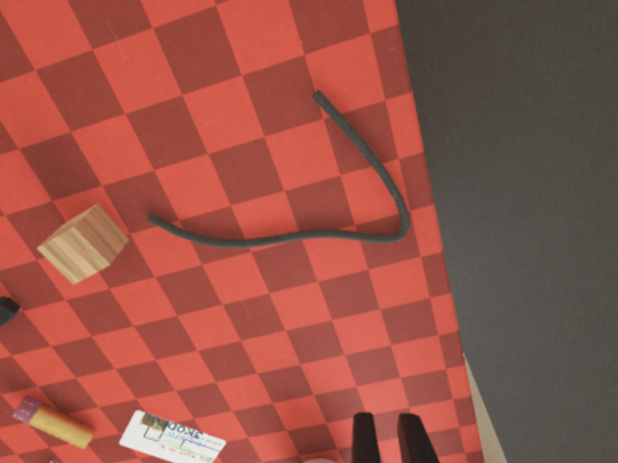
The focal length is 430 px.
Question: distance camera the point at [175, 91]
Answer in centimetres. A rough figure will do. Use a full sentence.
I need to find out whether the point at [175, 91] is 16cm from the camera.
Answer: Along the camera's viewing axis, the point at [175, 91] is 25cm out.

